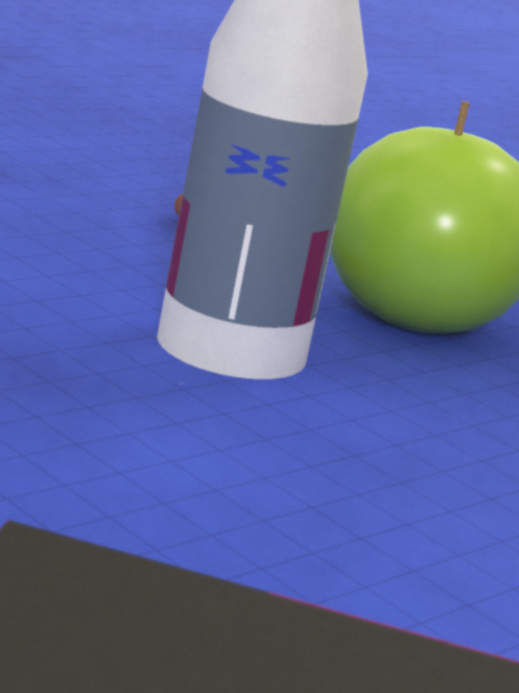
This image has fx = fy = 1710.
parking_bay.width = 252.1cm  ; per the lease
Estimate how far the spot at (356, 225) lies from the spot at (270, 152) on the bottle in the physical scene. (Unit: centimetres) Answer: 6.8cm
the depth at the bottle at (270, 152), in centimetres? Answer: 43.8cm
